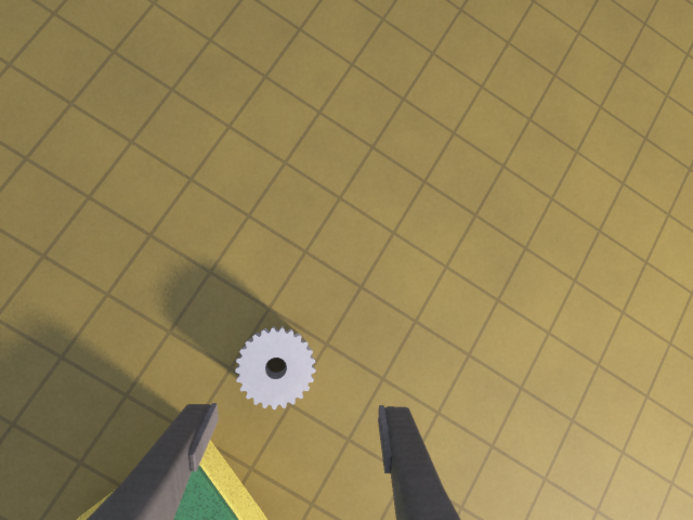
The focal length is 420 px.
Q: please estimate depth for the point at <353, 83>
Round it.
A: 0.24 m
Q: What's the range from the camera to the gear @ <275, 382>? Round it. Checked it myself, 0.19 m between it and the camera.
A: 0.19 m
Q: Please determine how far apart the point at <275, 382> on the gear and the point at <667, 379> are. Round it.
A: 0.23 m
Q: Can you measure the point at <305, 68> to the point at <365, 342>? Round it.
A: 0.15 m
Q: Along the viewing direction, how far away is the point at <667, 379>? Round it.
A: 0.24 m
